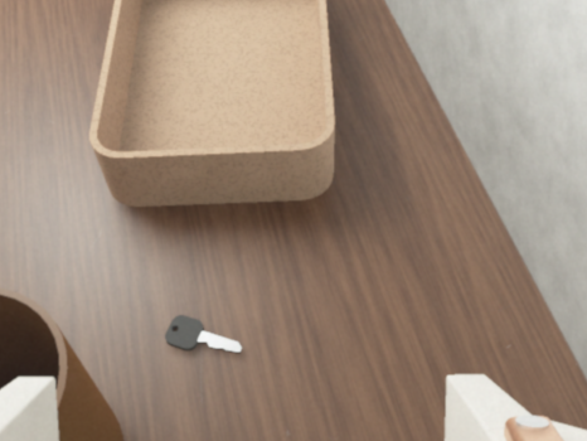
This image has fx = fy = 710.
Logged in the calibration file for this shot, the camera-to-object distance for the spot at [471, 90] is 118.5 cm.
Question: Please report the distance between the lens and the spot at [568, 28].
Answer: ~87.1 cm

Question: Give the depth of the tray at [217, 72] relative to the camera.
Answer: ~52.1 cm

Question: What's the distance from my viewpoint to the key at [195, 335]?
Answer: ~39 cm

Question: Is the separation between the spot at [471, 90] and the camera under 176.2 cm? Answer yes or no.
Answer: yes

